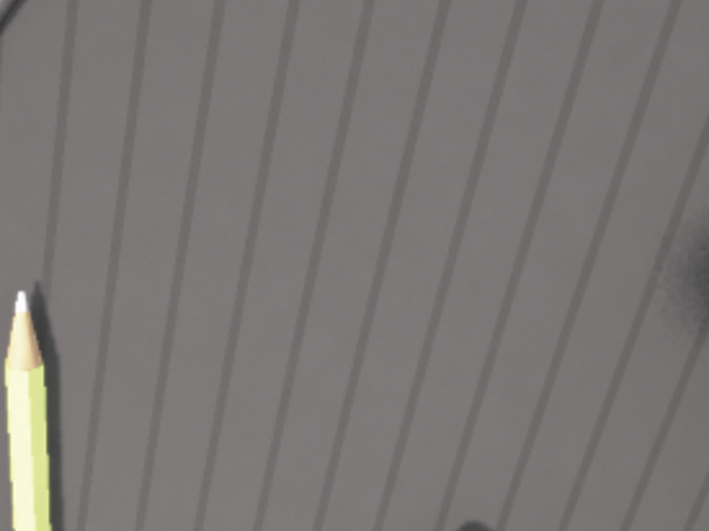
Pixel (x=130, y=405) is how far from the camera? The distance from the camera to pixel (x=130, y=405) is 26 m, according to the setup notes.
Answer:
I think there's been a mix-up: it looks like 26.5 centimetres, not 26 m.
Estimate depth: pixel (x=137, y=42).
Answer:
Roughly 23.2 centimetres
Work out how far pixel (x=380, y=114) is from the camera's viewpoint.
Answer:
Roughly 22.9 centimetres
